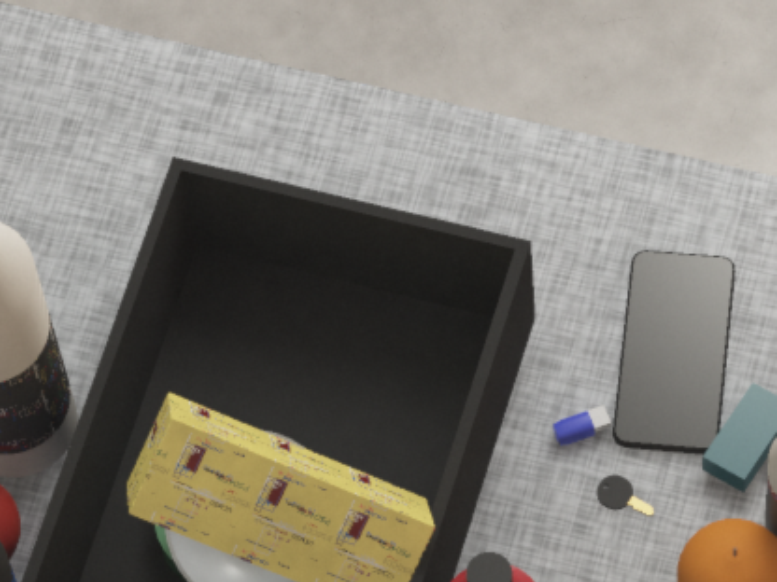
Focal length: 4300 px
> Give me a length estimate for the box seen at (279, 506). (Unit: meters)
Roughly 0.2 m
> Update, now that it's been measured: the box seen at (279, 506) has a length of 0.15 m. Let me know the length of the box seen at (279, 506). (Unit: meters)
0.15 m
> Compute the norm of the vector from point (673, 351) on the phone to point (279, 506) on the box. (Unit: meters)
Roughly 0.27 m
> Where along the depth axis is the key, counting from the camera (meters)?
Roughly 2.28 m
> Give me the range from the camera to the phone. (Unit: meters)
Roughly 2.31 m
